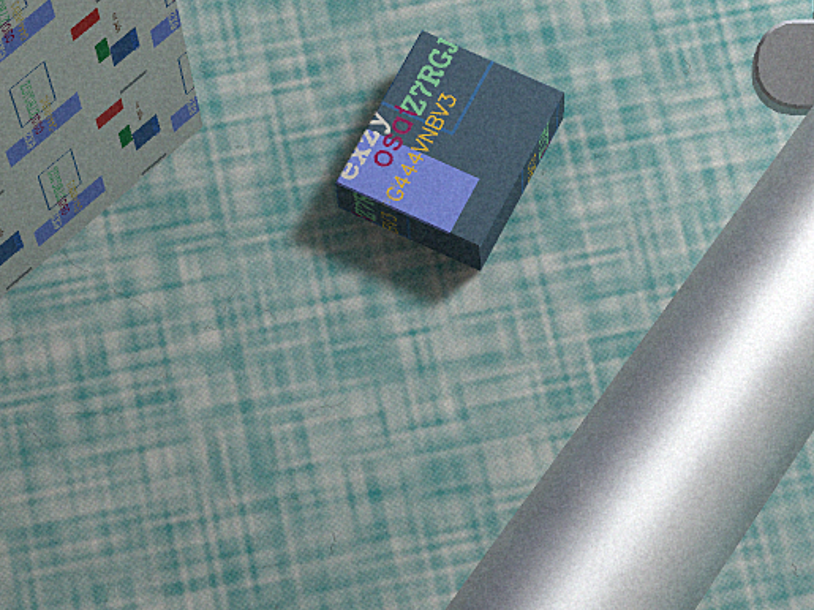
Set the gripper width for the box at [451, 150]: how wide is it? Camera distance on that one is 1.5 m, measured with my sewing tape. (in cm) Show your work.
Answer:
Depth = 150.0 cm, as given
Edge pixels: (377, 109), (524, 189)
Size in pixels = √((524 − 377)² + (189 − 109)²) = 167 px
Focal length ≈ 3160 px
Actual size = depth × size in pixels ÷ focal length = 150.0 × 167 ÷ 3160 = 7.9 cm
